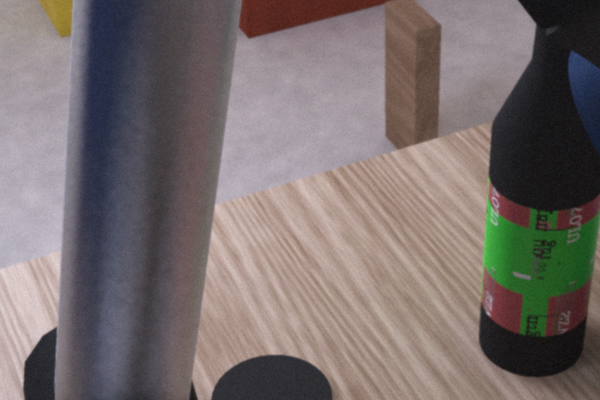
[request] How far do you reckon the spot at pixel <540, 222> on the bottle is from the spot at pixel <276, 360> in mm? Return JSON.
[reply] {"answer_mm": 224}
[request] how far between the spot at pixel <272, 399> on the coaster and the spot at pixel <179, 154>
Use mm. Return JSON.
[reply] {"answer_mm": 406}
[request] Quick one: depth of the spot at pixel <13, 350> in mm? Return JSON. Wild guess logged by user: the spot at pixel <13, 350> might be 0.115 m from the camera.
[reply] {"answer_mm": 922}
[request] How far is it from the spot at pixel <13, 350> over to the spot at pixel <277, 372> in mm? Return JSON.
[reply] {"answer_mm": 200}
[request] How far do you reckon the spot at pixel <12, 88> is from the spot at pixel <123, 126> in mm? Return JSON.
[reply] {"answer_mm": 2269}
